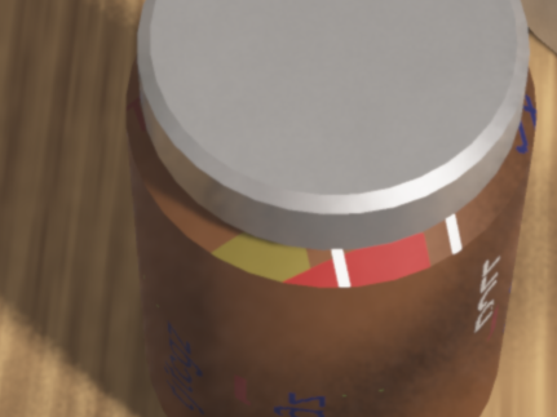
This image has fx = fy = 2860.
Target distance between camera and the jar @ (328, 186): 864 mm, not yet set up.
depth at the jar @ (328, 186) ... 418 mm
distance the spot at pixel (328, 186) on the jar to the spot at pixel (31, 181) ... 134 mm
